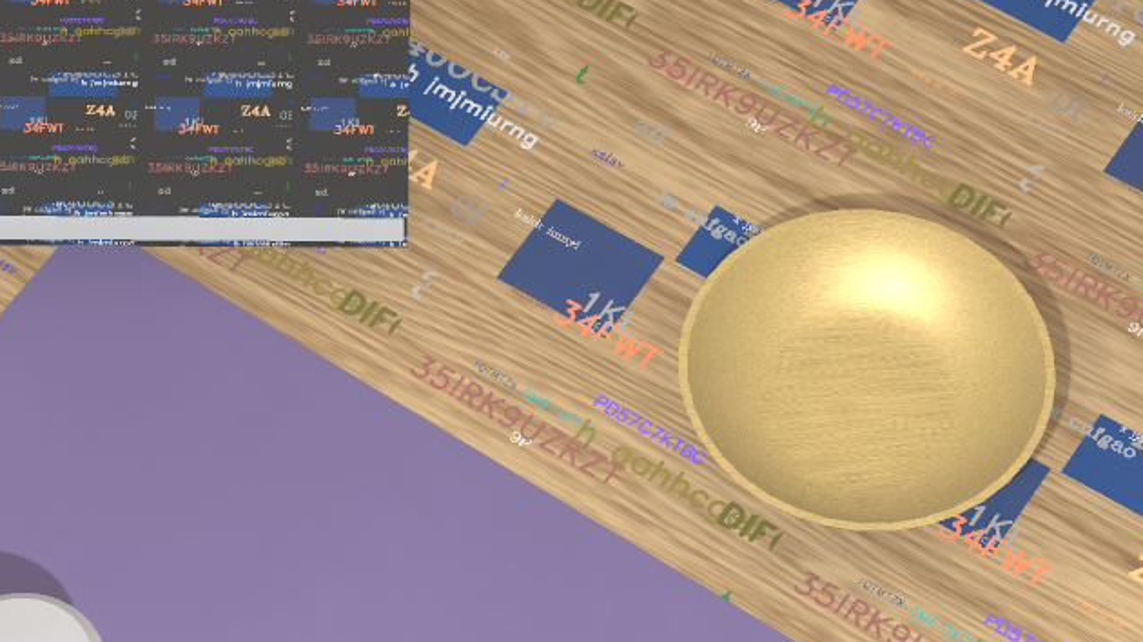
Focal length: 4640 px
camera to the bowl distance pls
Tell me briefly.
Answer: The camera is 160 cm from the bowl.
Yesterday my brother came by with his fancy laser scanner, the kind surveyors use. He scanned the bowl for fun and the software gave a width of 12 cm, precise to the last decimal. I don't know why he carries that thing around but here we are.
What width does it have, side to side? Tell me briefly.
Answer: 12 cm
